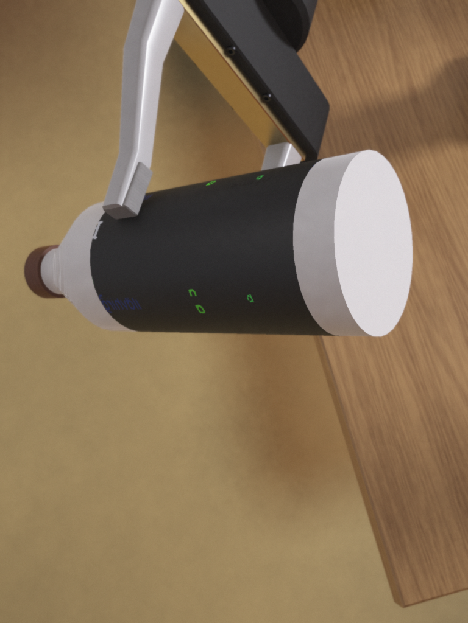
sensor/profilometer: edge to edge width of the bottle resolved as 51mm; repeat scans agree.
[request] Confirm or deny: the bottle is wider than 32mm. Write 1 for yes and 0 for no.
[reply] 1
